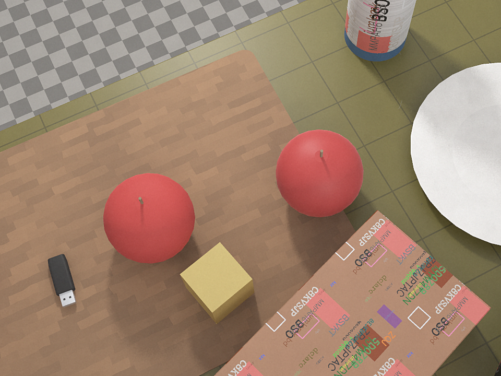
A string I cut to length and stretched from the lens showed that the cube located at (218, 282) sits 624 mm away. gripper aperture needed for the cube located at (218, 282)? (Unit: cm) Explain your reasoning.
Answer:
Distance = 62.4 cm (your figure)
Edges: (196, 300), (239, 264)
Size in pixels = sqrt((239 - 196)^2 + (300 - 264)^2) = 56 px
Focal length: about 740 px
Actual size = distance * size in pixels / focal length = 62.4 * 56 / 740 = 4.7 cm
